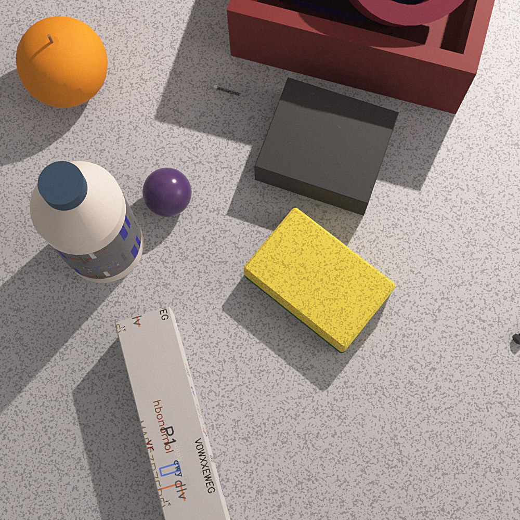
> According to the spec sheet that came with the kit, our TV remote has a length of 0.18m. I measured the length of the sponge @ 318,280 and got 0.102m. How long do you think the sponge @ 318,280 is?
0.102m
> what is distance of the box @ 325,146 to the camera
0.689m
